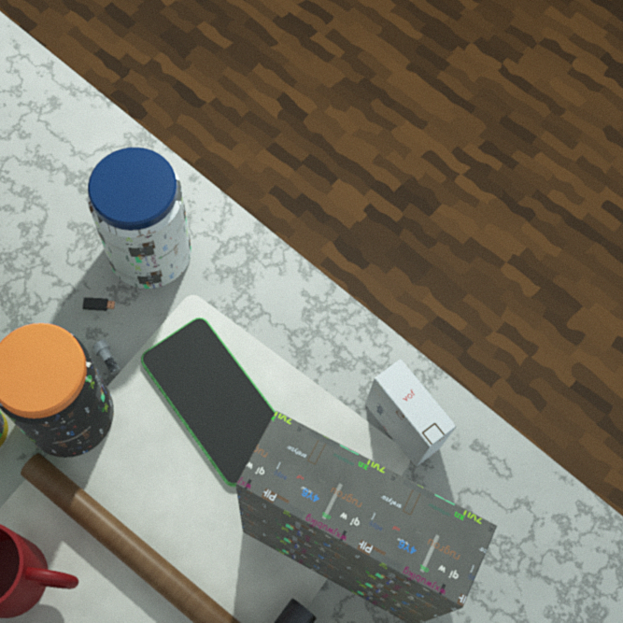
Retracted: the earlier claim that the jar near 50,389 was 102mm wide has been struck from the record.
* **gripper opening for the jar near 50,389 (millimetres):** 80
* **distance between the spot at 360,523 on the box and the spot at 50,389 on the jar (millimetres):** 271
